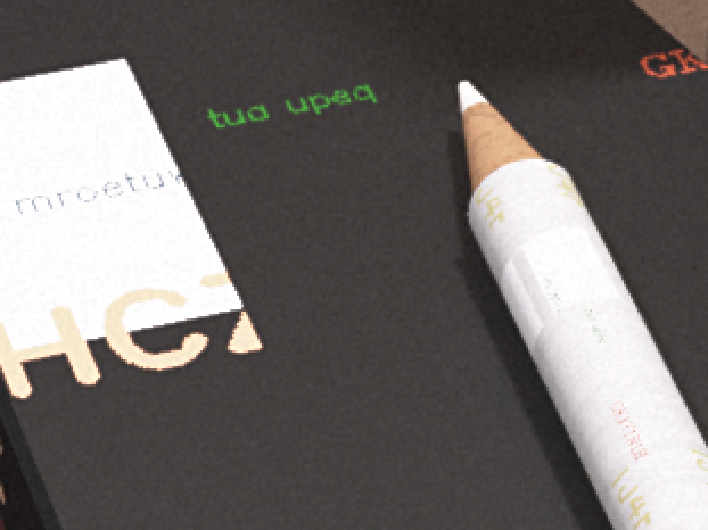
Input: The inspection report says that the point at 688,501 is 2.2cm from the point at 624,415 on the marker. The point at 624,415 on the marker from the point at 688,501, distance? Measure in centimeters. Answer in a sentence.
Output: As the crow flies, the point at 624,415 on the marker to the point at 688,501 is 2.2cm.
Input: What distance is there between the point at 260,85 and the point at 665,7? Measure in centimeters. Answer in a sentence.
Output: From the point at 260,85 to the point at 665,7 it is 7.3cm.
